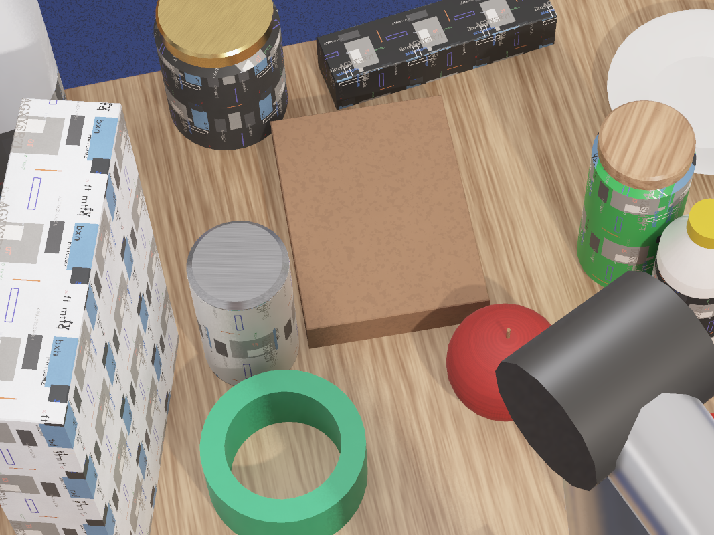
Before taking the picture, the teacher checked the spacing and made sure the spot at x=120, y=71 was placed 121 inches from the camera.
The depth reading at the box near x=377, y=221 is 63.4 inches.
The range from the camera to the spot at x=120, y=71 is 121 inches.
